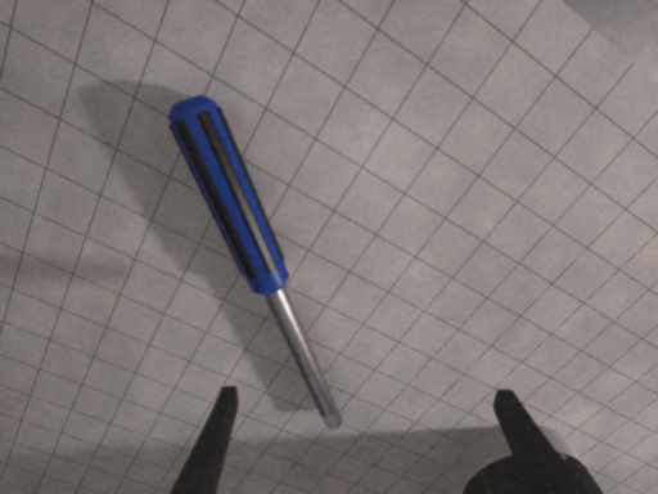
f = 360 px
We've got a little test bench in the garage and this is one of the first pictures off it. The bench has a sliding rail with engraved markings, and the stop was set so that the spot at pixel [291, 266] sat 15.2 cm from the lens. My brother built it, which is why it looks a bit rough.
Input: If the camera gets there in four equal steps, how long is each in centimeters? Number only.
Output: 3.8
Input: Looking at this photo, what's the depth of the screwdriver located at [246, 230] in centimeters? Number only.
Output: 12.7
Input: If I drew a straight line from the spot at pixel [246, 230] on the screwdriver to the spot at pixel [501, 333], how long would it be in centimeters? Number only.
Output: 12.6
